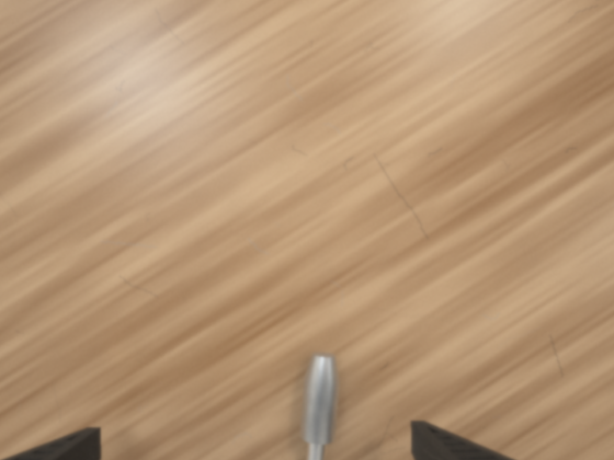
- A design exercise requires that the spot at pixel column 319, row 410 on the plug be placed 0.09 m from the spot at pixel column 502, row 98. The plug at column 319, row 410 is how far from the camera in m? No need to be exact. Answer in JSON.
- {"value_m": 0.12}
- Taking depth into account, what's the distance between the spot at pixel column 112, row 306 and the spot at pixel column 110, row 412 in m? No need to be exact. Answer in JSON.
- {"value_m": 0.03}
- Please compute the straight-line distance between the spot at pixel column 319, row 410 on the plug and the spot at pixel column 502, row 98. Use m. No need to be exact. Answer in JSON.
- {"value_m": 0.1}
